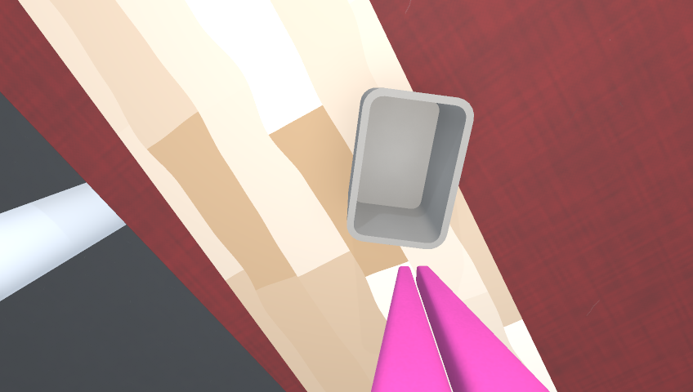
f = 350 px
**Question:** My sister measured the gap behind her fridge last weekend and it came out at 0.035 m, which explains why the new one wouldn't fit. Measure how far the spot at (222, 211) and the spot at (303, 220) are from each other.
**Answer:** 0.065 m.

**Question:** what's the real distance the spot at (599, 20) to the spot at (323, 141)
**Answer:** 0.205 m.

